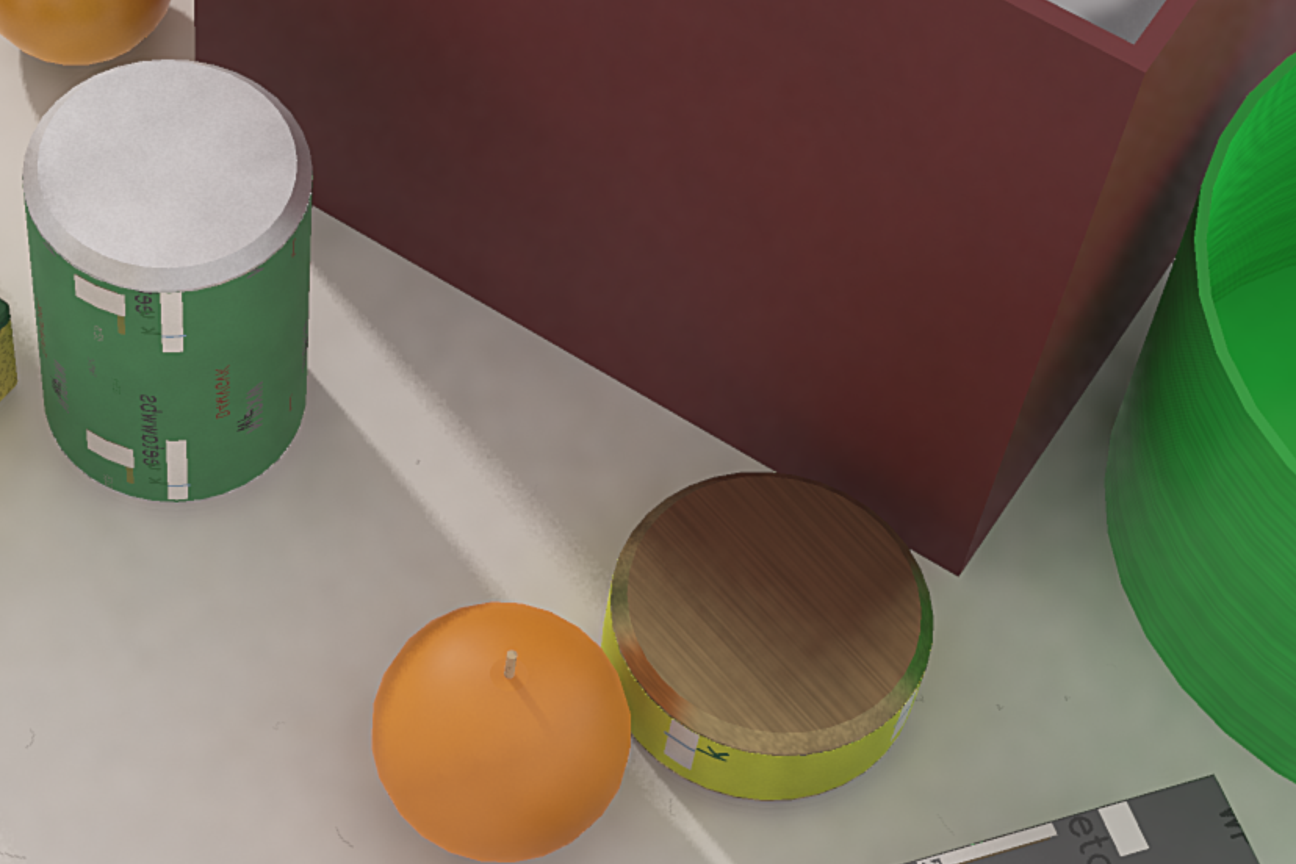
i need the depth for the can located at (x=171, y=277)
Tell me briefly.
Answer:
Around 79.4 centimetres.
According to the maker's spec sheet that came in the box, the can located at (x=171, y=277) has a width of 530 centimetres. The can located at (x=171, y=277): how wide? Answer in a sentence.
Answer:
Roughly 7.1 centimetres. The 530 centimetres figure must have the wrong number or unit.
